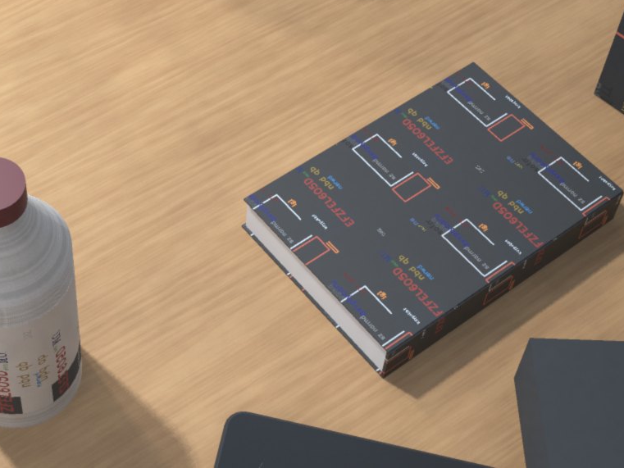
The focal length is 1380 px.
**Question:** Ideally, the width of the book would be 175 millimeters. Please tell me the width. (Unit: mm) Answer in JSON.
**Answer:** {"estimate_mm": 126}

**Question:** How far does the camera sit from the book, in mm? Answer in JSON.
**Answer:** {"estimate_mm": 767}

